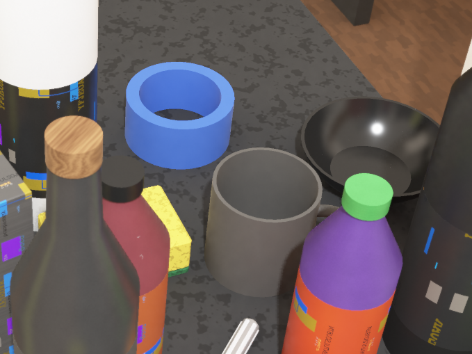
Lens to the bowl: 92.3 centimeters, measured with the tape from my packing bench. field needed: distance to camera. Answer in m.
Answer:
0.923 m
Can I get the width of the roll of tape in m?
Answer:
roughly 0.09 m
